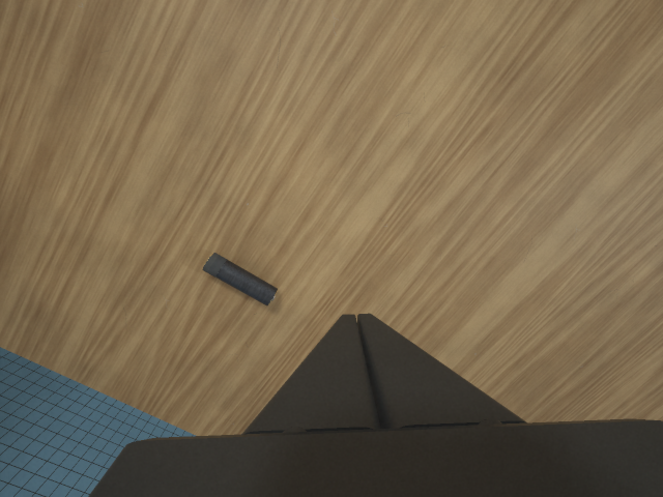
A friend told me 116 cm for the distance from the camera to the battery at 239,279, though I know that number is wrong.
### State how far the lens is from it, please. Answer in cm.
18.2 cm

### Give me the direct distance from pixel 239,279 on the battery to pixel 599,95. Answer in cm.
25.7 cm

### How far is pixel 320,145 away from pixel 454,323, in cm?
16.7 cm

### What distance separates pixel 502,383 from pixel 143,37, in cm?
35.4 cm

